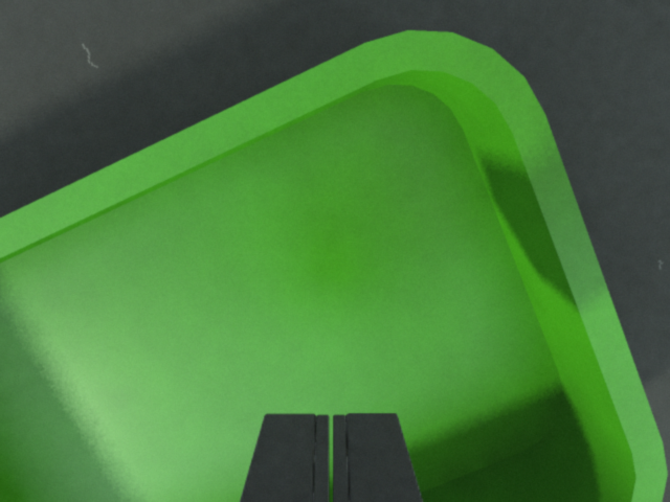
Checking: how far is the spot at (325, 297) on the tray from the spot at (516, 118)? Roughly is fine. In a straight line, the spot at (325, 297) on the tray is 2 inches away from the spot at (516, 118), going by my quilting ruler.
2 inches.
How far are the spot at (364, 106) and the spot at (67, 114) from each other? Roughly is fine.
2 inches.
